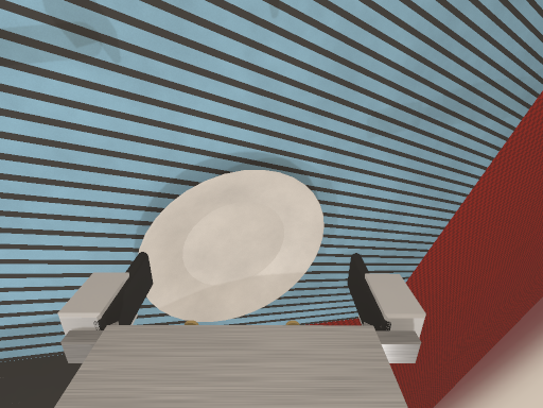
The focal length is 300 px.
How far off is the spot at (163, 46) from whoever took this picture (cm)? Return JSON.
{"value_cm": 22.5}
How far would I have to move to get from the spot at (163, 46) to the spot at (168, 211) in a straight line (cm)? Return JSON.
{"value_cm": 13.7}
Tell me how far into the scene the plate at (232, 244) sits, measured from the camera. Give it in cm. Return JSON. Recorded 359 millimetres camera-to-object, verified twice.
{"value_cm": 35.9}
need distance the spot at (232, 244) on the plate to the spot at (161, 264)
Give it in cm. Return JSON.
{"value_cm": 8.2}
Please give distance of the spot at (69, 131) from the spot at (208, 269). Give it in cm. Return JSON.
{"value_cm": 20.5}
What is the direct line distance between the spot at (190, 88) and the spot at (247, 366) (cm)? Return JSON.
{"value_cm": 23}
